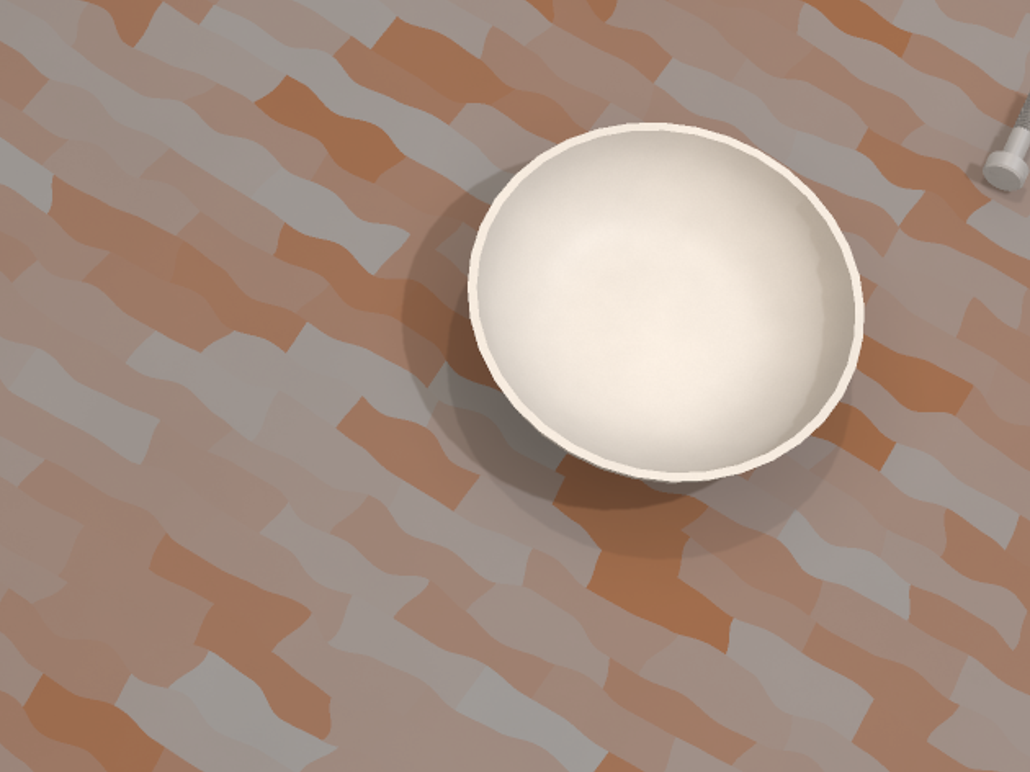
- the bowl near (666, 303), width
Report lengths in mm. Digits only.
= 130
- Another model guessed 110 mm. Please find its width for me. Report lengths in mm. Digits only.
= 130
